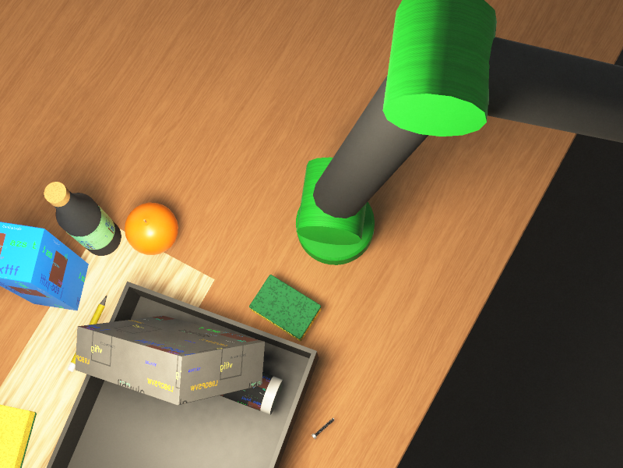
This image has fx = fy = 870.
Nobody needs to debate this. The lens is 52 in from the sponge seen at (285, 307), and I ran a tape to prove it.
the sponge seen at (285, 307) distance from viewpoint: 52 in
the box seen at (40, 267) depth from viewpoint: 46.8 in
